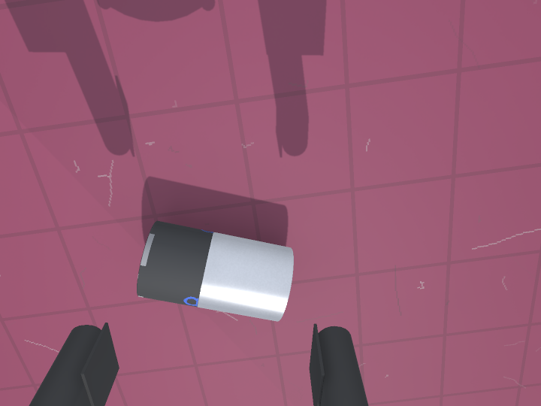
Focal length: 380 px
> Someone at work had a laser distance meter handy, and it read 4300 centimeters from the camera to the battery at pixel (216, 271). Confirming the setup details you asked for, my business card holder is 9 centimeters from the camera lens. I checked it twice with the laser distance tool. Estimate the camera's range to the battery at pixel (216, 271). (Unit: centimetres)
Roughly 15.3 centimeters. The 4300 centimeters figure must have the wrong number or unit.
